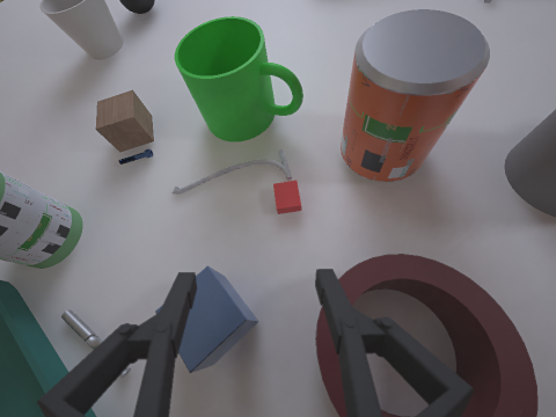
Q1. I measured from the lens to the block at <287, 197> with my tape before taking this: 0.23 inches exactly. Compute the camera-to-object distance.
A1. I think there's been a mix-up: it looks like 9.5 inches, not 0.23 inches.

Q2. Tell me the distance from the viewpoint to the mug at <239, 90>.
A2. ~8.9 inches.

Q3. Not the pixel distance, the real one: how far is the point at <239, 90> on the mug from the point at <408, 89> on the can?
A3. ~5.2 inches.

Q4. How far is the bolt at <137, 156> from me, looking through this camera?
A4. ~11.2 inches.

